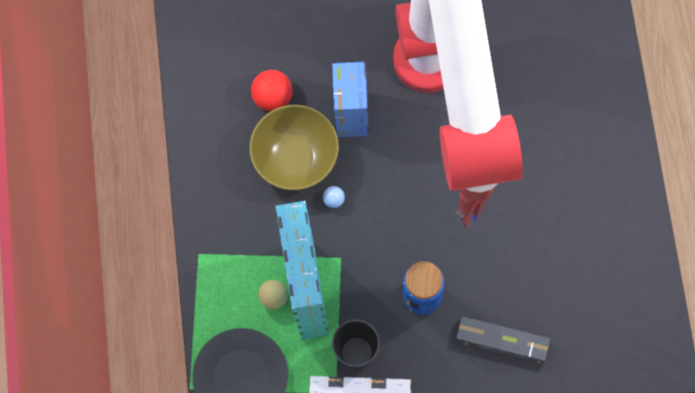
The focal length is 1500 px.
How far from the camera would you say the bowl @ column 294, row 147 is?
approx. 3.03 m

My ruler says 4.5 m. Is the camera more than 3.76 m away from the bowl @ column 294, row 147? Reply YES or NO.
YES

